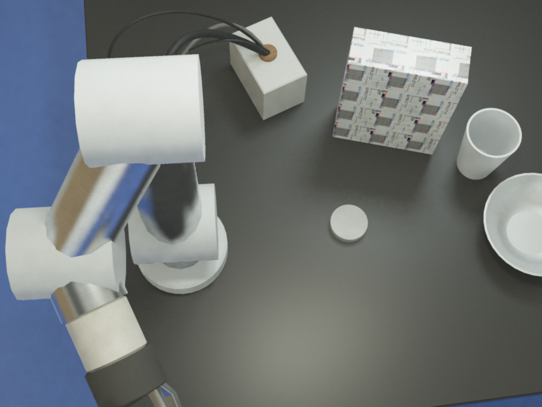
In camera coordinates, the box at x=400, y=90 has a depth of 107 cm.
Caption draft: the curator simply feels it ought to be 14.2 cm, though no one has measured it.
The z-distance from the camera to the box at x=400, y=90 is 107 cm.
